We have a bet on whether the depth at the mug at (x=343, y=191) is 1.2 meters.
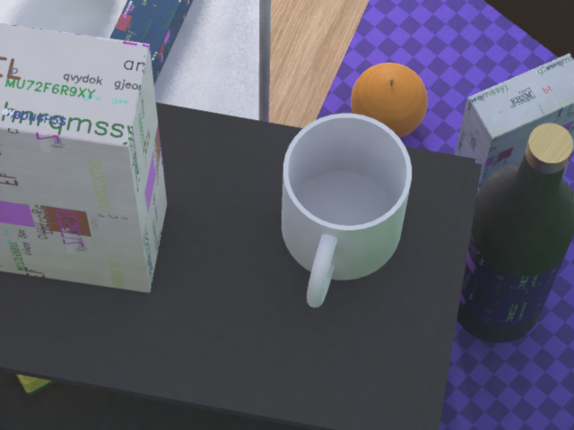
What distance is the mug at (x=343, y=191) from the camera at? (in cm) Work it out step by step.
Real size ≈ 7.9 cm
Opposite edges: (282, 210), (404, 210)
Size in pixels = 404 - 282 = 122 px
Focal length ≈ 1820 px
Distance = focal length · real size / size in pixels = 1820 · 7.9 / 122 = 117.9 cm
